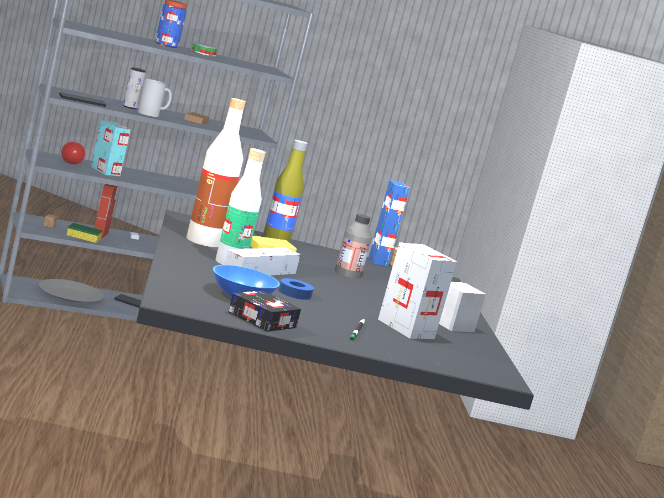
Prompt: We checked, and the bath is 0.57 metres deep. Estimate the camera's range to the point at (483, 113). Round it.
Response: Around 4.9 metres.

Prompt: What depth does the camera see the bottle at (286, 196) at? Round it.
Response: Around 2.7 metres.

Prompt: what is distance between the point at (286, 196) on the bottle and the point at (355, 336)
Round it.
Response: Around 0.6 metres.

